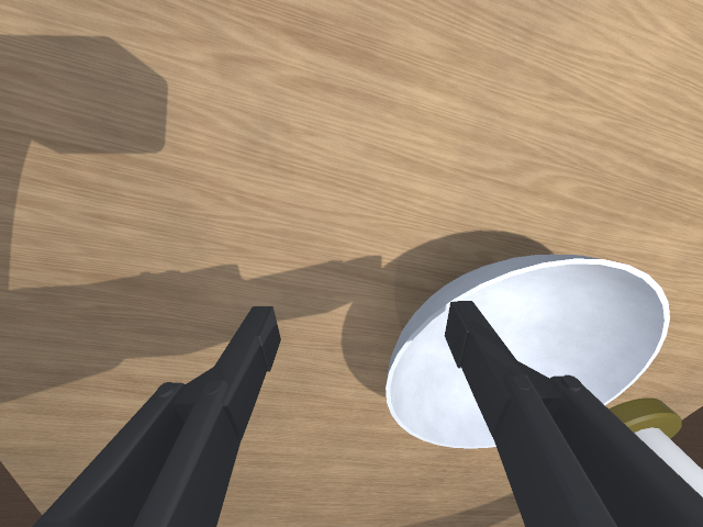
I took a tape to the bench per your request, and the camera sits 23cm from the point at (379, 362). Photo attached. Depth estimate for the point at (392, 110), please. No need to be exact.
13cm.
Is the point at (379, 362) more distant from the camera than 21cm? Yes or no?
Yes.
